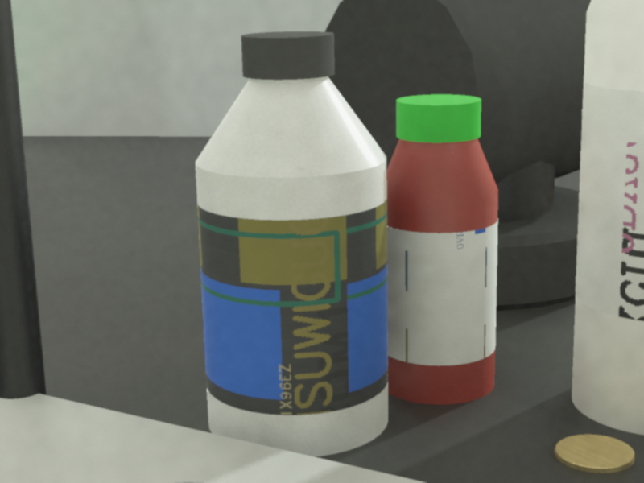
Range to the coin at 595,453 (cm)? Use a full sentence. The depth of the coin at 595,453 is 35 centimetres.
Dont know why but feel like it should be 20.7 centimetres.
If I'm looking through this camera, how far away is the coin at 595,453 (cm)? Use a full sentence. The camera sees the coin at 595,453 at a depth of 35 centimetres.
